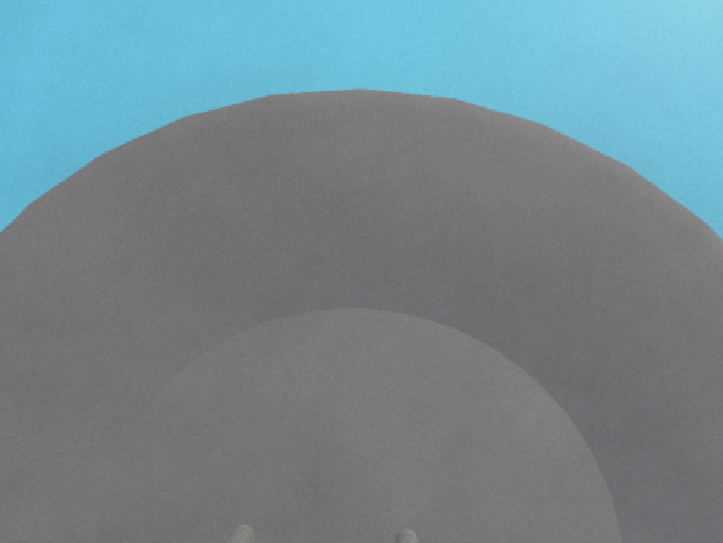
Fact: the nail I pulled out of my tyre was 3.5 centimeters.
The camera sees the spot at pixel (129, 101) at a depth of 15.9 centimeters.
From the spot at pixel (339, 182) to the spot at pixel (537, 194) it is 3.6 centimeters.
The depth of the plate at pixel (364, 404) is 15.5 centimeters.
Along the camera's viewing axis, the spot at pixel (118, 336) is 15.2 centimeters out.
